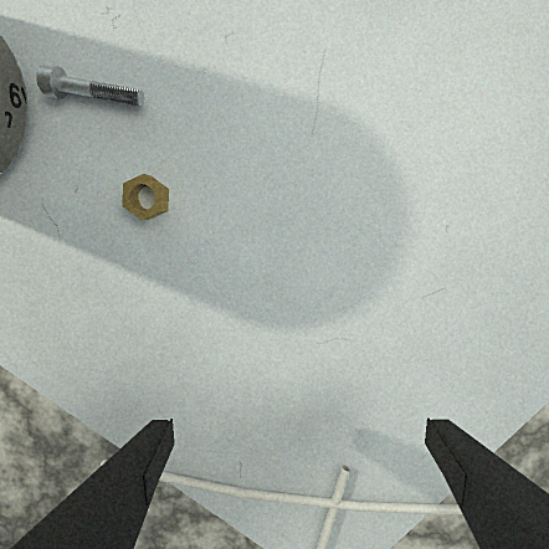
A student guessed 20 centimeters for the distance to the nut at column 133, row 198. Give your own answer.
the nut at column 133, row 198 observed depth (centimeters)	15
